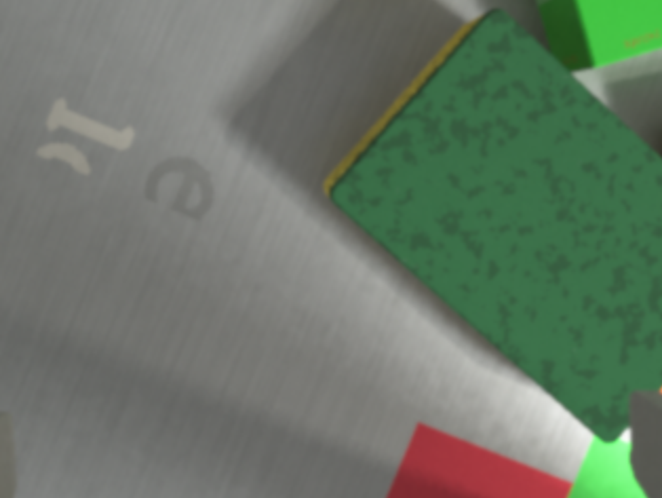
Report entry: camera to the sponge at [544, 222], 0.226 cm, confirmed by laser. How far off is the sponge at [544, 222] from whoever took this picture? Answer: That 0.226 cm doesn't fit this picture. I'd estimate 0.226 m.
